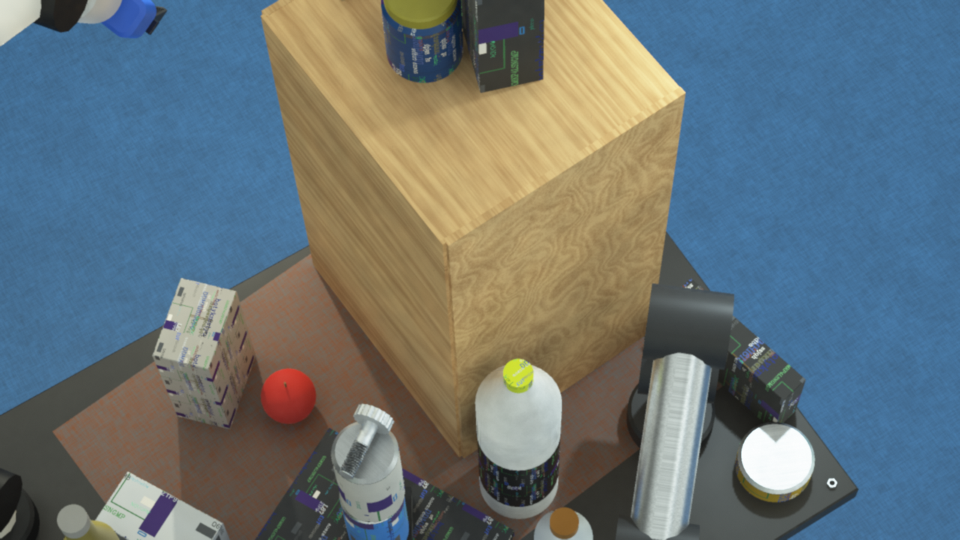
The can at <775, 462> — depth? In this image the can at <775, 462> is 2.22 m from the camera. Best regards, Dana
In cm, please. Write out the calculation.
Depth ≈ 222.0 cm (from the question)
No estimate is needed, so the answer is 222.0 cm.
